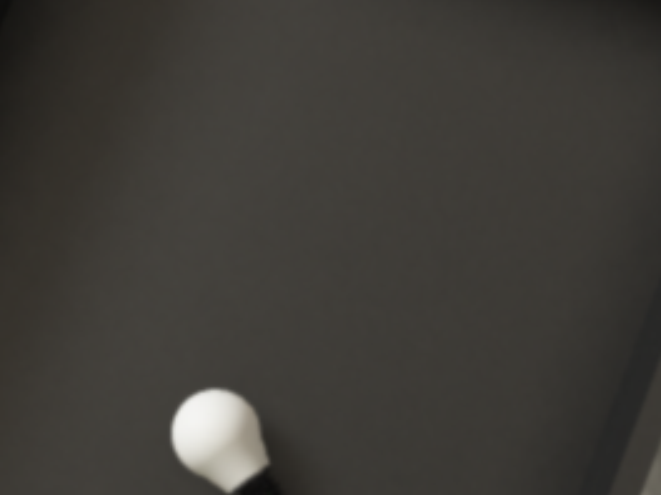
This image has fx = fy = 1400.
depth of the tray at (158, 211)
~35.7cm
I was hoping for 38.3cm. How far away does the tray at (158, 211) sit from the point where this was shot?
~35.7cm
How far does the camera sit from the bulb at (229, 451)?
~32.7cm
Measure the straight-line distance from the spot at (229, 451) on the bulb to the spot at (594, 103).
~12.8cm
